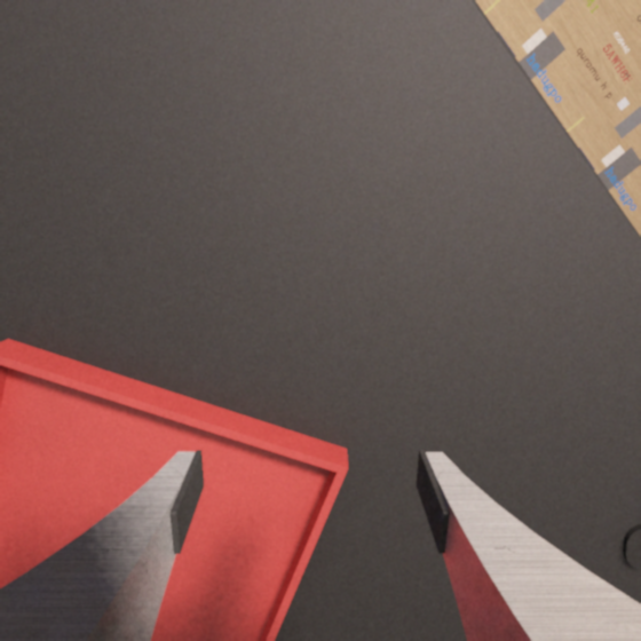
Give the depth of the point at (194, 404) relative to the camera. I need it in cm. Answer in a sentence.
The distance between the lens and the point at (194, 404) is 22.4 centimeters.

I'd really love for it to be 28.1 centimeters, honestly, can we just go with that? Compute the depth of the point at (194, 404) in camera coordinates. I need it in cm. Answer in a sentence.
The distance from the camera to the point at (194, 404) is 22.4 centimeters.

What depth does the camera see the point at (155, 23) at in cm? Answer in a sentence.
Measured from the camera, the point at (155, 23) is 18.4 centimeters away.

